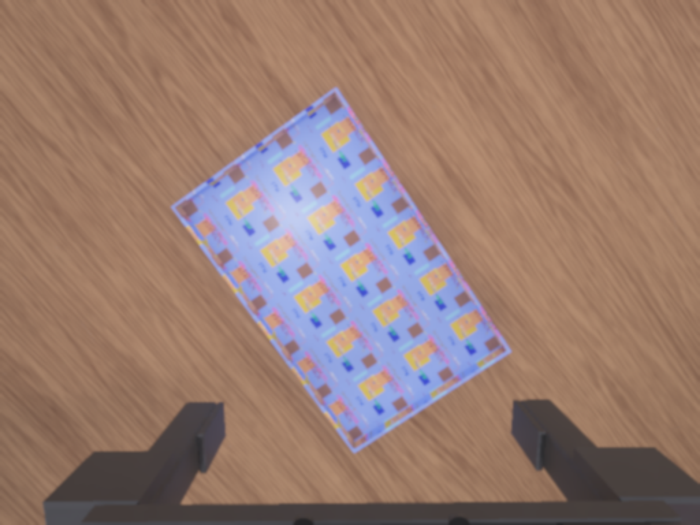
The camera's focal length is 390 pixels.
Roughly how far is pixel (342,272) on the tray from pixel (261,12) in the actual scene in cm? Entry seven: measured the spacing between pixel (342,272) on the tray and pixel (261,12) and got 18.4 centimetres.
Straight line: 18.4 centimetres.

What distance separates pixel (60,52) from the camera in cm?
The camera is 26.5 centimetres from pixel (60,52).

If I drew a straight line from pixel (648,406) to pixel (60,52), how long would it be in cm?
49.5 centimetres

